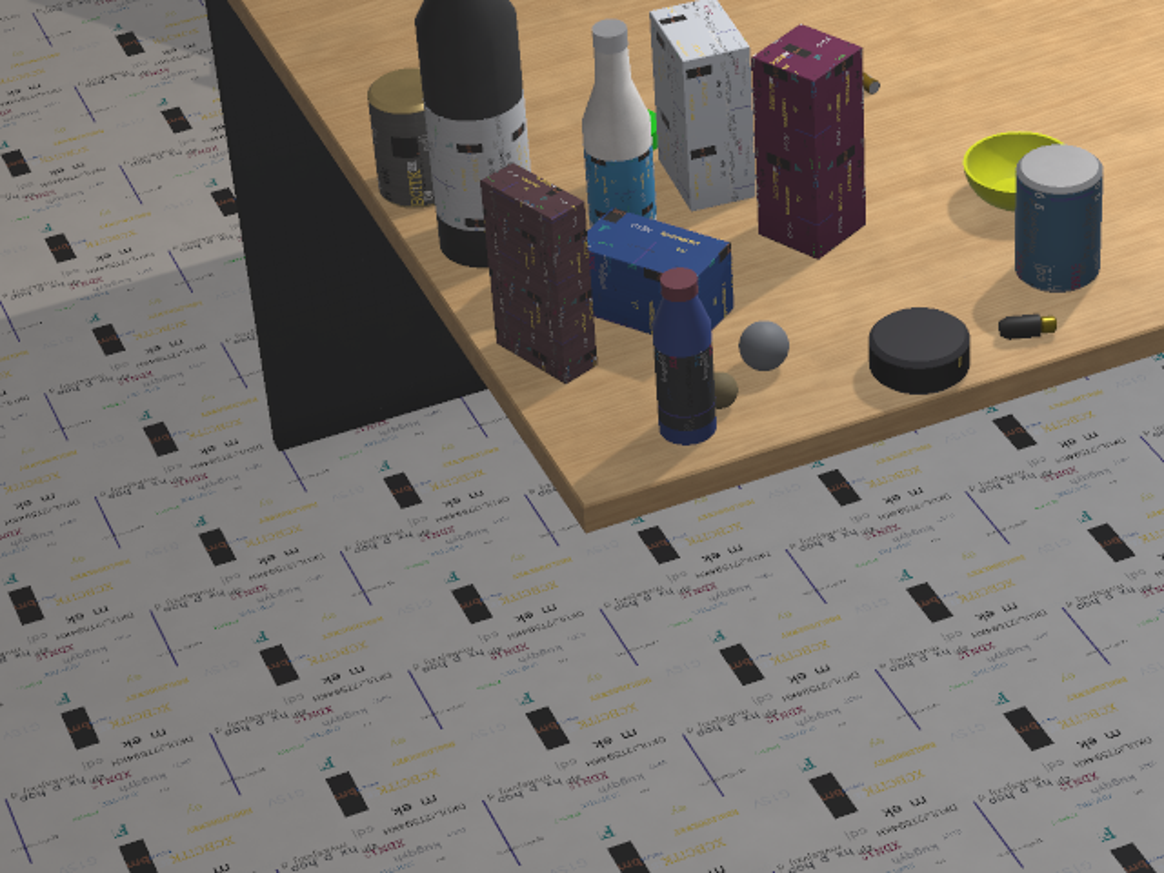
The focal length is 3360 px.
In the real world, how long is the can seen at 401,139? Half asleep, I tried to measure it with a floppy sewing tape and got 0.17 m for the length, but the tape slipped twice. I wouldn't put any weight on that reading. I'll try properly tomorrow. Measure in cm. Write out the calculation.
Depth ≈ 306.9 cm
Edge pixels: (392, 71), (407, 205)
Span in pixels = √((407 − 392)² + (205 − 71)²) = 135 px
Physical span = depth × span in pixels / focal length = 306.9 × 135 / 3360 = 12.3 cm
